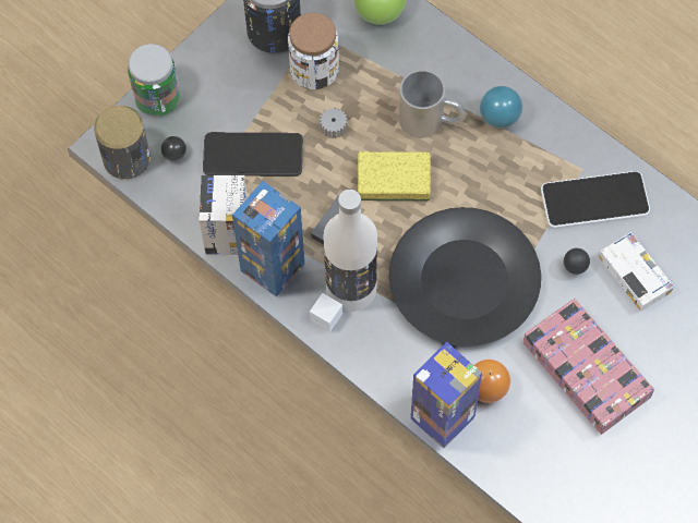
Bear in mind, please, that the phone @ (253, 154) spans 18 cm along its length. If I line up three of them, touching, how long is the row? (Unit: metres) 0.54 m
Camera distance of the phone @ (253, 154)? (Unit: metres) 3.35 m
